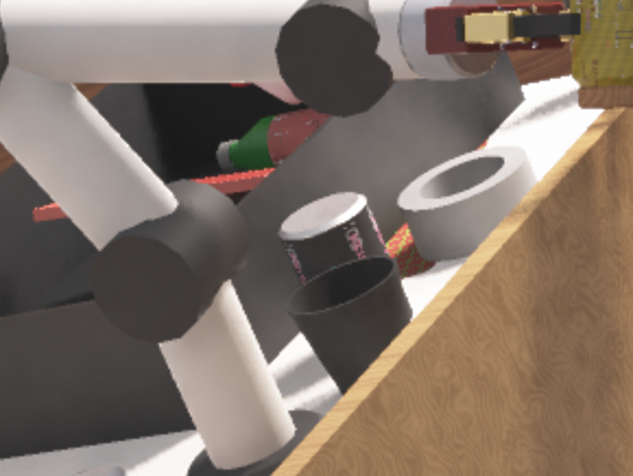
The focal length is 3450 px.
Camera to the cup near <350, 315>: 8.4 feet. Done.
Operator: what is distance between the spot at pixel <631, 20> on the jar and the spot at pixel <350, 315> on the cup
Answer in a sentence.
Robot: I get 1.5 feet.
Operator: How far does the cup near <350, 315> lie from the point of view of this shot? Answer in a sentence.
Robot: No need to estimate: it's 8.4 feet.
